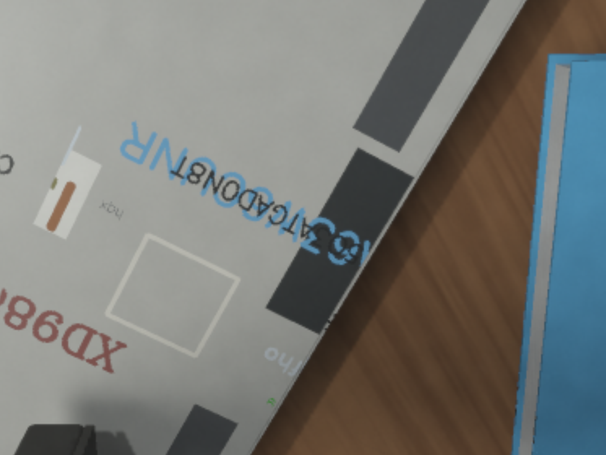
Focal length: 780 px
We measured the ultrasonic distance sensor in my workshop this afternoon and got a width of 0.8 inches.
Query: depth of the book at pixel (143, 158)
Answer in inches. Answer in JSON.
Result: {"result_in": 5.8}
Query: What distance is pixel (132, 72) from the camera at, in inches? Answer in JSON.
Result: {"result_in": 5.6}
